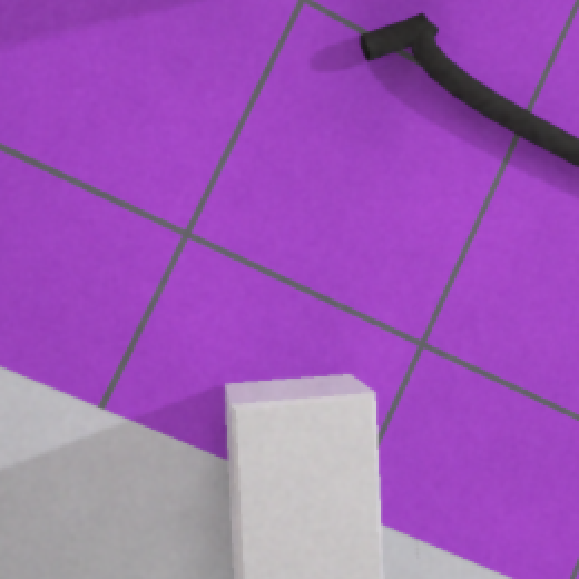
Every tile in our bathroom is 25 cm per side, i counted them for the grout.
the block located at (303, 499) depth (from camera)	16.1 cm
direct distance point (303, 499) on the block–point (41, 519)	5.6 cm
